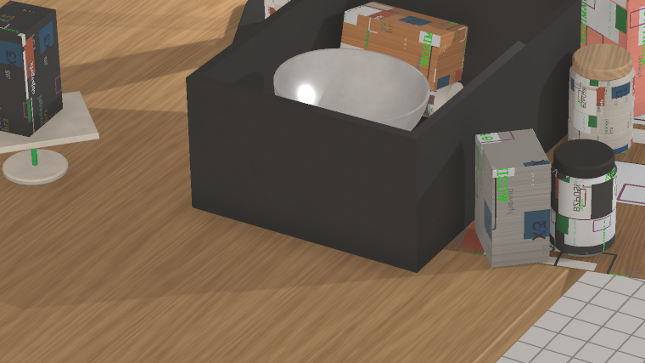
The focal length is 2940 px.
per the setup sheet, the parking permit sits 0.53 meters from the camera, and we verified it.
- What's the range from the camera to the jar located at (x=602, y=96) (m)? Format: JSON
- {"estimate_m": 3.45}
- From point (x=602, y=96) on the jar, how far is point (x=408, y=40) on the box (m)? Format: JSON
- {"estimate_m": 0.24}
